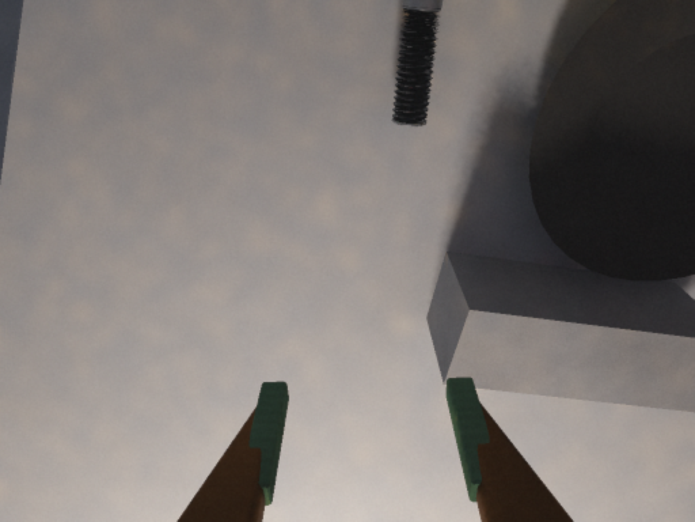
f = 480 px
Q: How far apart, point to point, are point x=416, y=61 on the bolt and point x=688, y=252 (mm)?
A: 174
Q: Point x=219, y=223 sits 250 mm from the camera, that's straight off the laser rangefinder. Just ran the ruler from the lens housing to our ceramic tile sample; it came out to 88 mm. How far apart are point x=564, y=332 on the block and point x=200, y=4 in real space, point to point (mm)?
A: 213
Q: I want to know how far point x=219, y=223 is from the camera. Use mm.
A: 250
